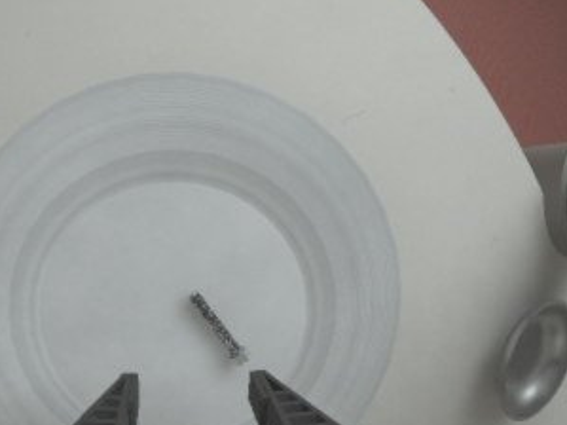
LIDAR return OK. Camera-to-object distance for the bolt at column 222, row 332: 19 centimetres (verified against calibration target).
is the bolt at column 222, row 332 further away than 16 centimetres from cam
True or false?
True.
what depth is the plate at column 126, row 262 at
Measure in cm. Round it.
18 centimetres.
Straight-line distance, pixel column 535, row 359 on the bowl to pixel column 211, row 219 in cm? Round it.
28 centimetres.
